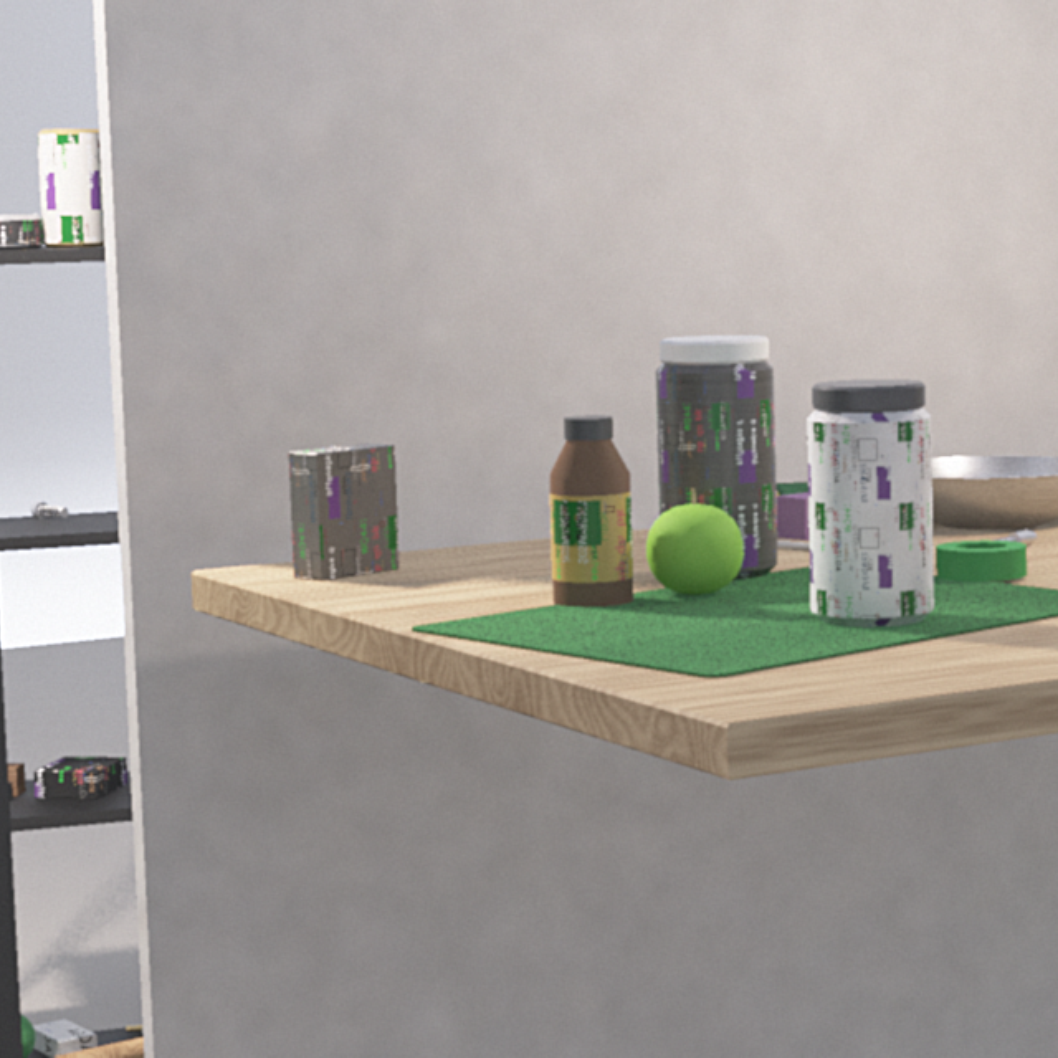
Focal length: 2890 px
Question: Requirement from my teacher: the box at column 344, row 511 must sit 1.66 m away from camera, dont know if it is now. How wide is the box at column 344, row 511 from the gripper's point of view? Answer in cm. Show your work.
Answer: Distance ~ 193.2 cm
Endpoints: (291, 514), (395, 510)
Size in the image = sqrt((395 - 291)**2 + (514 - 510)**2) = 104 px
Physical size = distance * size in the image / focal length = 193.2 * 104 / 2890 = 7.0 cm
